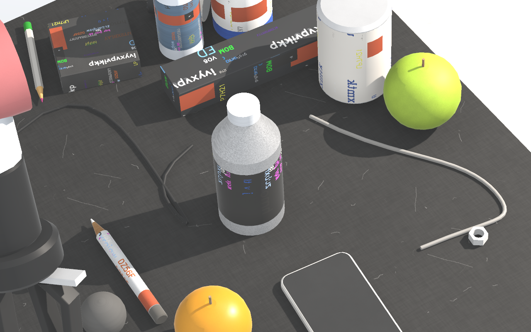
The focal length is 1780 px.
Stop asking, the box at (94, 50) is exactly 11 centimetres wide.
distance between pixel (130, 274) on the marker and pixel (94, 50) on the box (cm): 38
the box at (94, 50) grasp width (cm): 11
